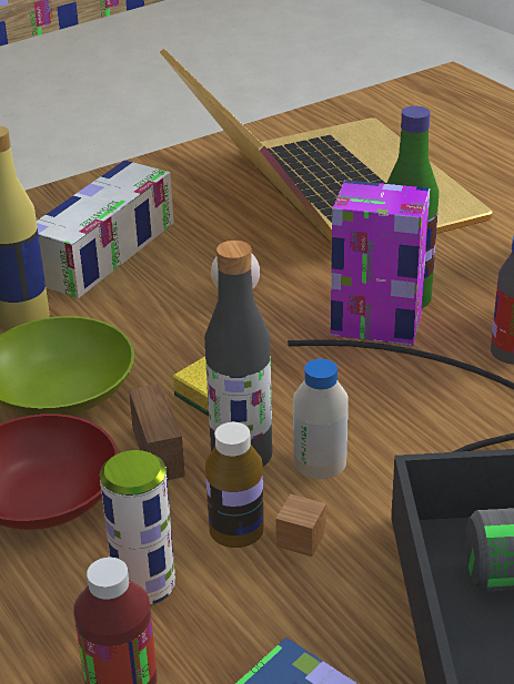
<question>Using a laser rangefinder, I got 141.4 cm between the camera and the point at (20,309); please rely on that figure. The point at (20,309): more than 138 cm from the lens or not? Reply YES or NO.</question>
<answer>YES</answer>
